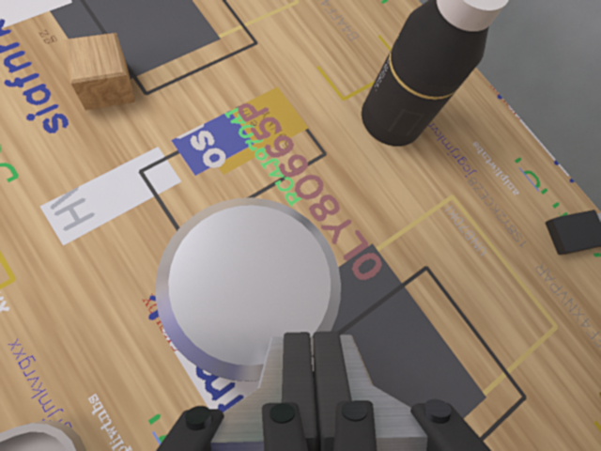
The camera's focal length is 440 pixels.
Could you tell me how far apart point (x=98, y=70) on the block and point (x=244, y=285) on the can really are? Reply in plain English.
Point (x=98, y=70) on the block and point (x=244, y=285) on the can are 19.3 cm apart.

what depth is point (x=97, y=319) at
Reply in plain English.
Point (x=97, y=319) has a depth from the camera of 23.8 cm.

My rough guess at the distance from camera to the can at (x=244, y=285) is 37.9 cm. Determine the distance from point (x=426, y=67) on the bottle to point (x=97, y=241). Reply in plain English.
The 3D distance between point (x=426, y=67) on the bottle and point (x=97, y=241) comes to 20.4 cm.

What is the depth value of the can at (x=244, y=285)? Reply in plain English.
The scene depth at the can at (x=244, y=285) is 12.2 cm.

